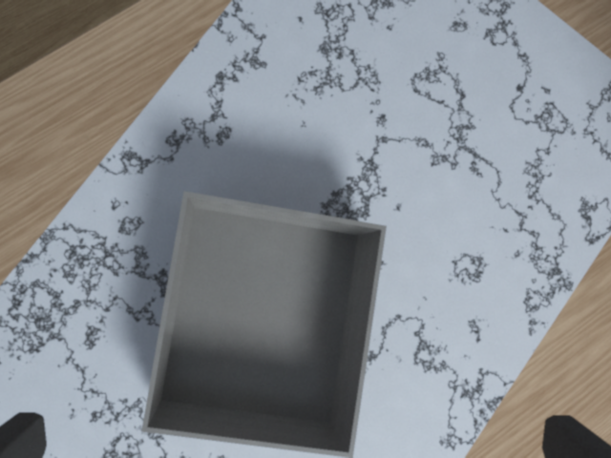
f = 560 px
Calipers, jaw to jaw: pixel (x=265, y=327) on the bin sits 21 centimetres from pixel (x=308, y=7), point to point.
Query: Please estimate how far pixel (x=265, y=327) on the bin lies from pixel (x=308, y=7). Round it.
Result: 21 centimetres.
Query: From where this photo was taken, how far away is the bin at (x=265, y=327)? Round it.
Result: Around 35 centimetres.
